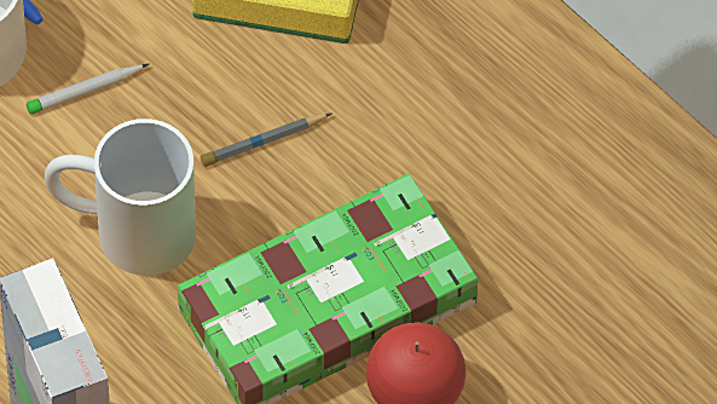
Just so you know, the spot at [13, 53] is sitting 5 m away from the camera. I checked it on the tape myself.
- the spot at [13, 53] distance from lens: 5 m
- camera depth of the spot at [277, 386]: 4.8 m
